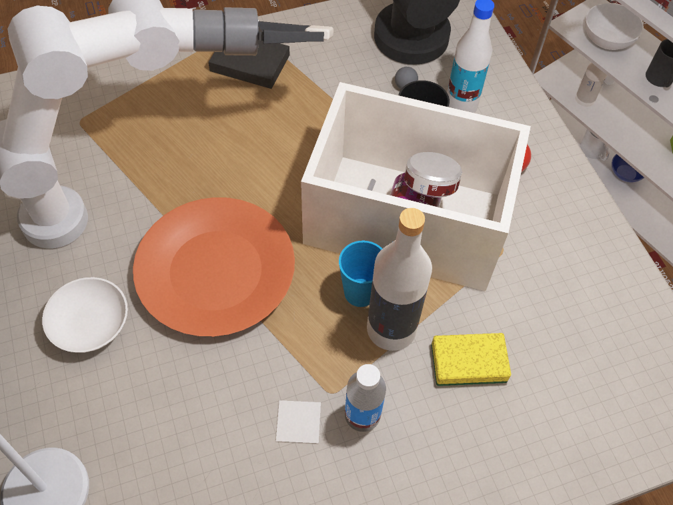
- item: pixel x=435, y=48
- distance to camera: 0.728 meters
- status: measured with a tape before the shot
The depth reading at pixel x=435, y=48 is 0.728 meters.
